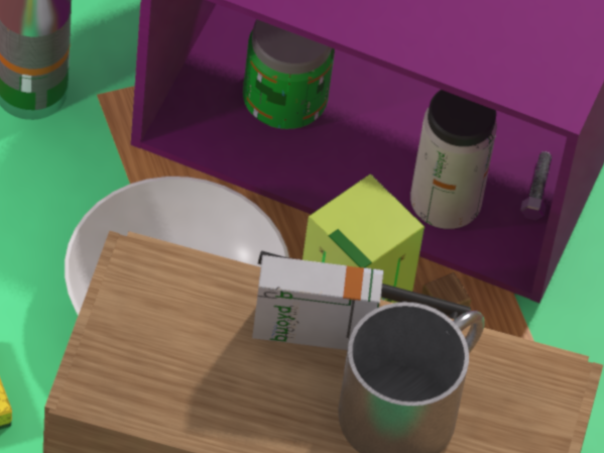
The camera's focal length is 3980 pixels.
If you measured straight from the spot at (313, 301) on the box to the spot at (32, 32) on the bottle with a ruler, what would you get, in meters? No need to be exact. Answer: 0.6
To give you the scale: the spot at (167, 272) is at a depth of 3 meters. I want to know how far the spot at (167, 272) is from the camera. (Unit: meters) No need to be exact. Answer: 3
